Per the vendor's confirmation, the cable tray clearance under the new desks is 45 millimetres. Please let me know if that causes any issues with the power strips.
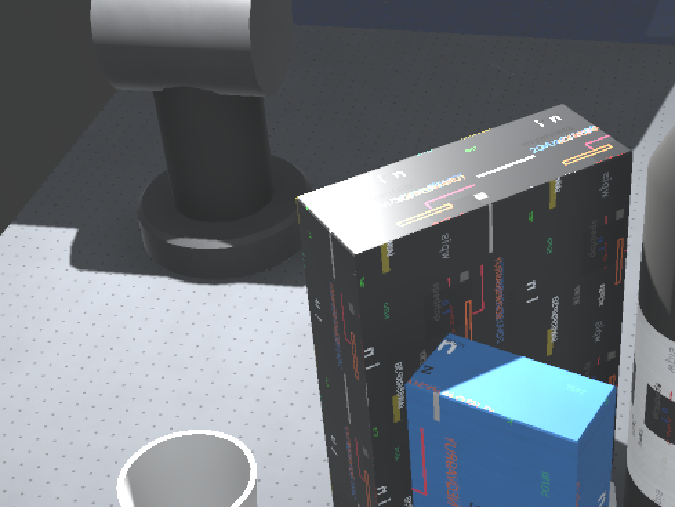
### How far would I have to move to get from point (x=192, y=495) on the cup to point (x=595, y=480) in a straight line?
237 millimetres

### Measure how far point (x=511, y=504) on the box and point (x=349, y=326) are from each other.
117 millimetres

